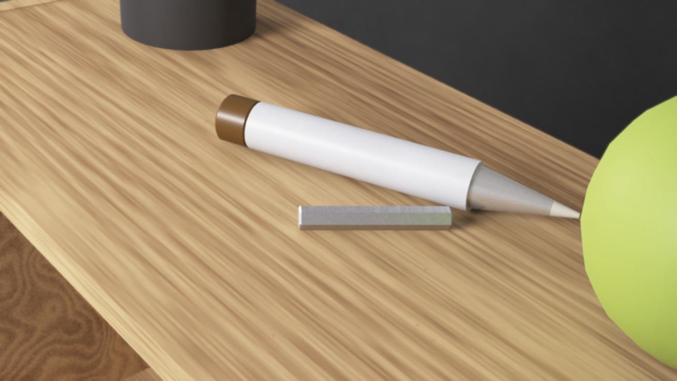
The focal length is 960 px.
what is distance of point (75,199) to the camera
298 millimeters.
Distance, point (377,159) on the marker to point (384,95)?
78 millimeters.
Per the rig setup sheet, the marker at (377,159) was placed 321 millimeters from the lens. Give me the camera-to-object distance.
321 millimeters.
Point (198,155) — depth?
343 millimeters.
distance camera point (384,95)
397 millimeters.
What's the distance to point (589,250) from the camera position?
247 millimeters.
